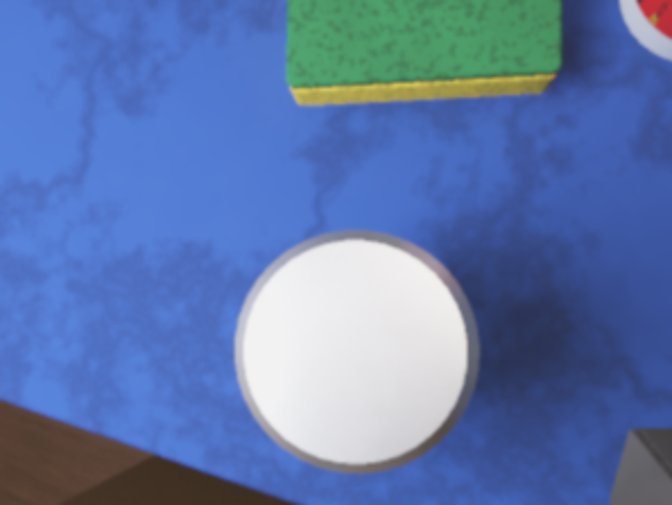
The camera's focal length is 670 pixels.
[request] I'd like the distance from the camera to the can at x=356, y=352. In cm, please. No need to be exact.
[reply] 20
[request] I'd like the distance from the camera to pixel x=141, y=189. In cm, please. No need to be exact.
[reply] 33
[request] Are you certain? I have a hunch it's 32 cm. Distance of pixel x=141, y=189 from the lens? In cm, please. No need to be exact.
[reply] 33
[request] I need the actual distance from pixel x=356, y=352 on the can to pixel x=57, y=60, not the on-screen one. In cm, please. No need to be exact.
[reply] 24
